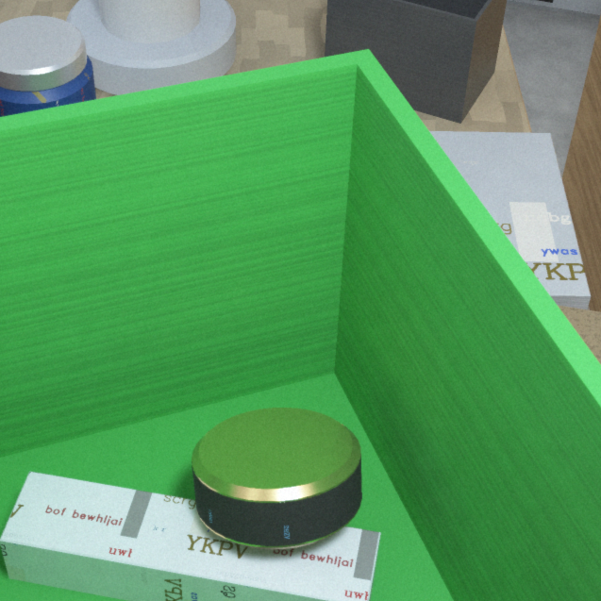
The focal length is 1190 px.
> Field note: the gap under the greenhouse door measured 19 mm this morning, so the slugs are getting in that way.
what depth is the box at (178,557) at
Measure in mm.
585
